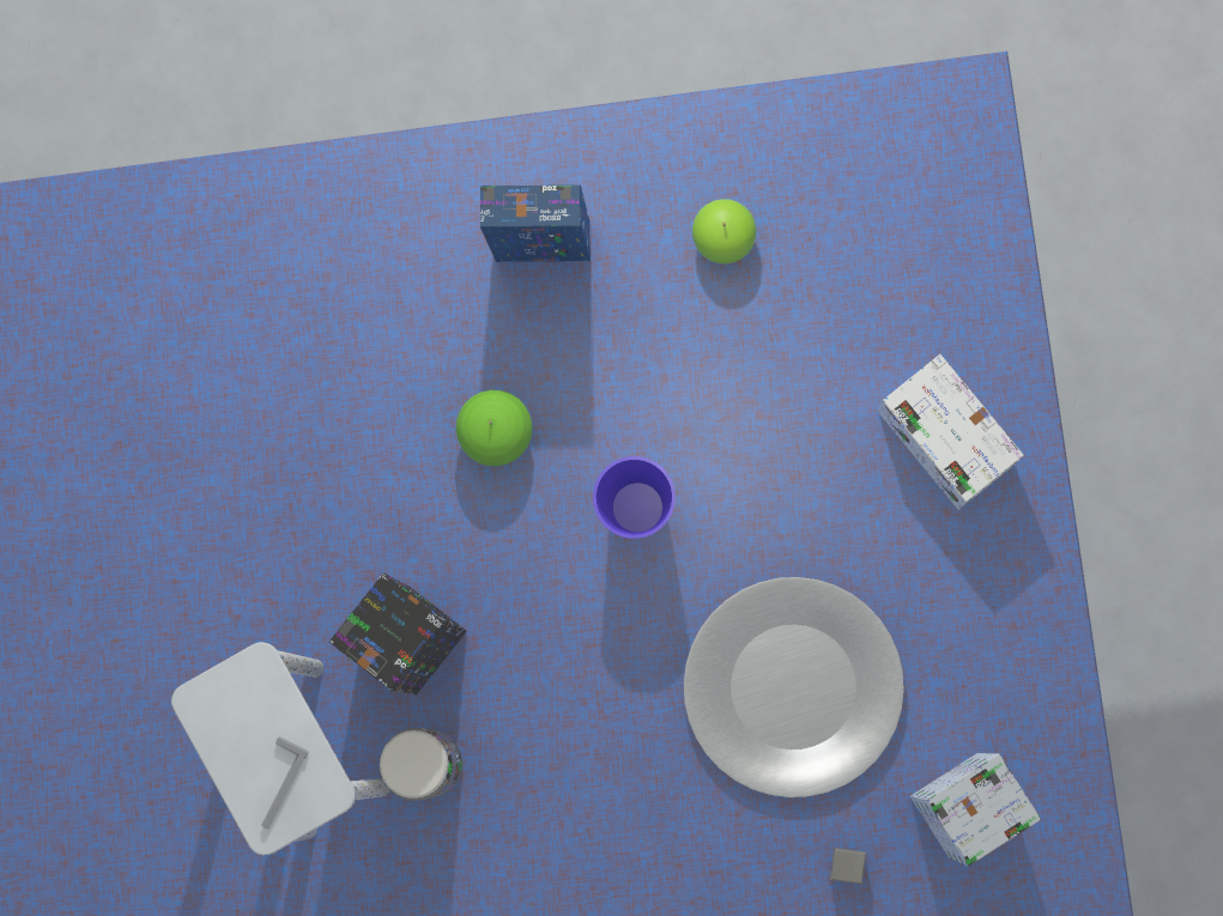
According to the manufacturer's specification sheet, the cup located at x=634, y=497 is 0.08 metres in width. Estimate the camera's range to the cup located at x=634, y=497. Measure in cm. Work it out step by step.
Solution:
True size: about 8.0 cm (your figure)
Edges: (605, 526), (663, 468)
Apparent size = sqrt((663 - 605)^2 + (526 - 468)^2) = 82 px
Focal length: about 2520 px
Distance = focal length * true size / apparent size = 2520 * 8.0 / 82 = 245.9 cm
